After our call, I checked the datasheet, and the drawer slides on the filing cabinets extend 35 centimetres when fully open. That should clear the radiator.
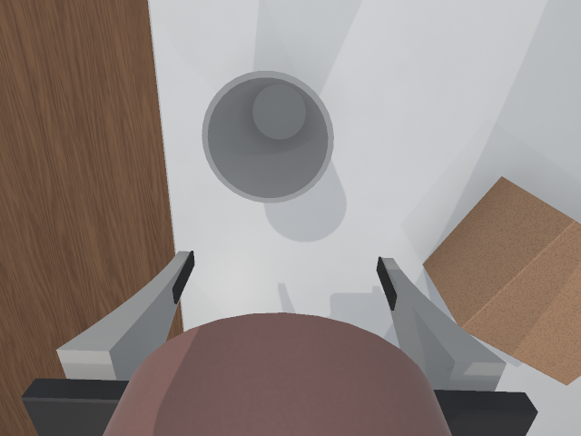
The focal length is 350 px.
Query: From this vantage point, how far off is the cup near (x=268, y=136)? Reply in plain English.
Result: I'd say 27.7 centimetres.
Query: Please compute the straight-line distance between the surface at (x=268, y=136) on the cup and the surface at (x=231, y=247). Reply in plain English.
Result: Roughly 11.1 centimetres in a straight line.
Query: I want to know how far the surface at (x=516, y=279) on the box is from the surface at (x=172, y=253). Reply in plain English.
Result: They're about 97.3 centimetres apart.
